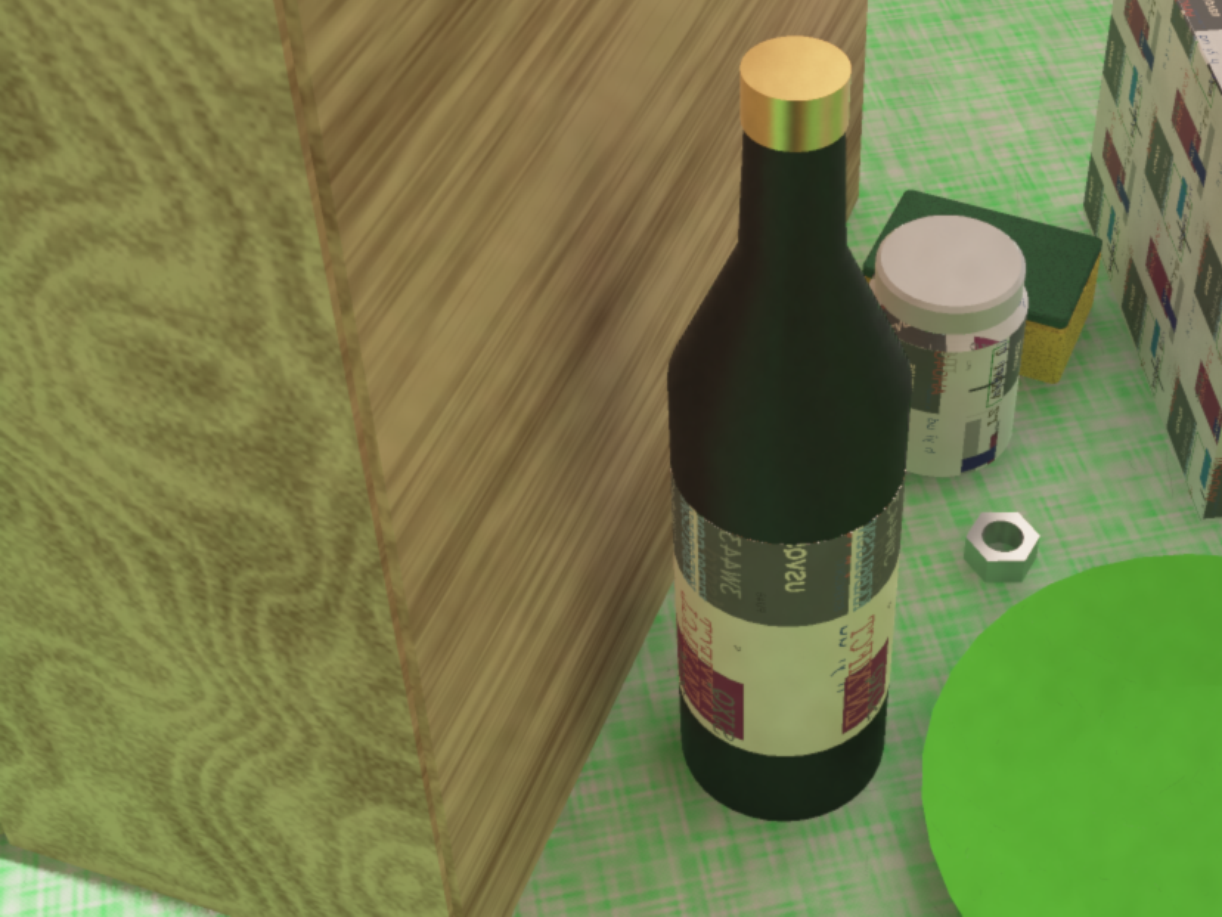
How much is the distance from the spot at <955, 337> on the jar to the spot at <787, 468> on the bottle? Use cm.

About 20.9 centimeters.

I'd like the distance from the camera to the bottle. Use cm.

About 59.3 centimeters.

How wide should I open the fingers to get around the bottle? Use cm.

About 7.3 centimeters.

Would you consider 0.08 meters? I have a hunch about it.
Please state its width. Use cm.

About 7.3 centimeters.

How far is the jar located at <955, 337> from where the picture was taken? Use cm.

About 78.5 centimeters.

